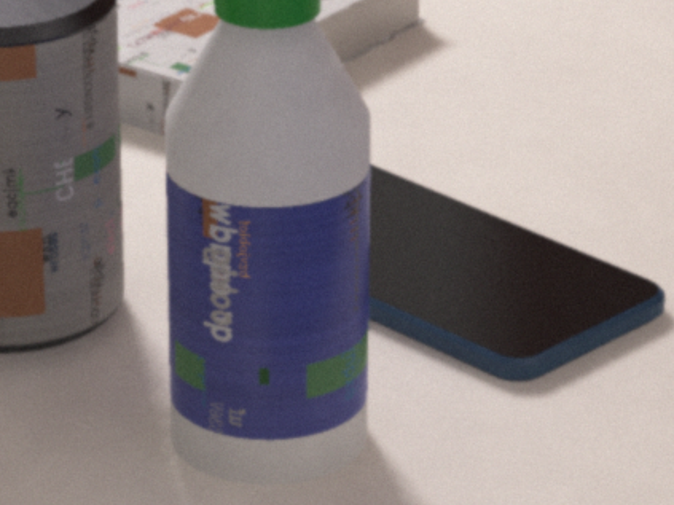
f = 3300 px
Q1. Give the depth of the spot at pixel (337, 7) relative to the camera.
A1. Somewhere near 123 cm.

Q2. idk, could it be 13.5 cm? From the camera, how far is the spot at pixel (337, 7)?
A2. Somewhere near 123 cm.

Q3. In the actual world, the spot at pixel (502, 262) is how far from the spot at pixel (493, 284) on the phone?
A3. That's roughly 1.7 cm.

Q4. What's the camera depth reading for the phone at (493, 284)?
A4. Its depth is about 105.8 cm.

